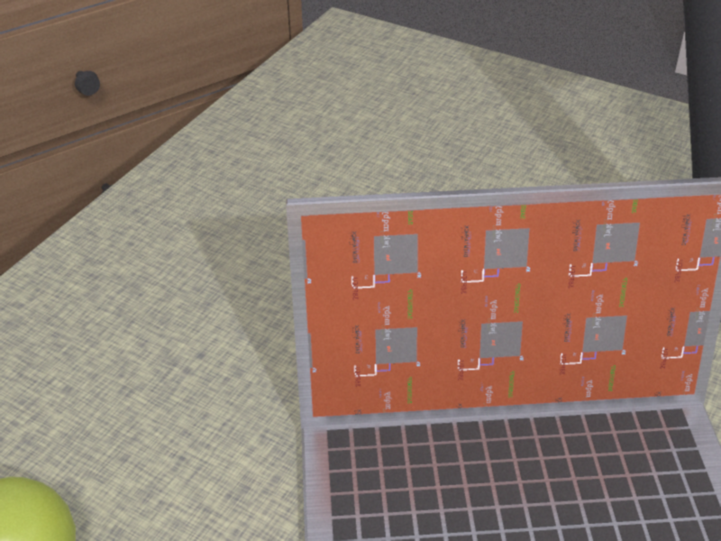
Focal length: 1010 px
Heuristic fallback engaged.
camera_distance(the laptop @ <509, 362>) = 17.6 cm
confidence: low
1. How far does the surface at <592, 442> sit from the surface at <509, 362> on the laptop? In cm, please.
approx. 8.4 cm
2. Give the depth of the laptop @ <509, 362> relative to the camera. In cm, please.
approx. 71.9 cm
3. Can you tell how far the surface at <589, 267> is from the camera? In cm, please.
approx. 68.2 cm
